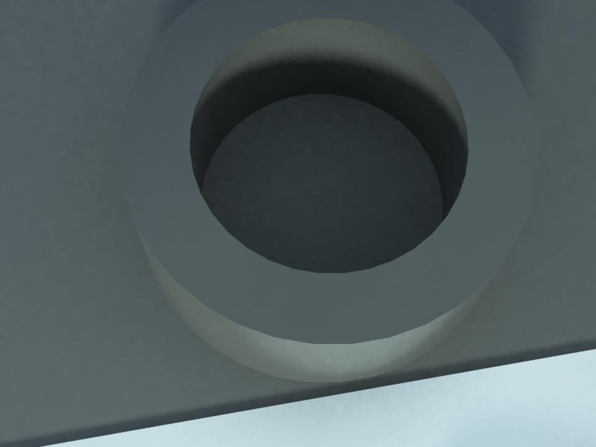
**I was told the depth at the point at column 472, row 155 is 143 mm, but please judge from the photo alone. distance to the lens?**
The camera is 299 mm from the point at column 472, row 155.

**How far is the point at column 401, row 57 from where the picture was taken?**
The point at column 401, row 57 sits about 320 mm away.

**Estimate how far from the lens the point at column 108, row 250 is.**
Maybe 338 mm.

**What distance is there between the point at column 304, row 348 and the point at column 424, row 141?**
Roughly 93 mm.

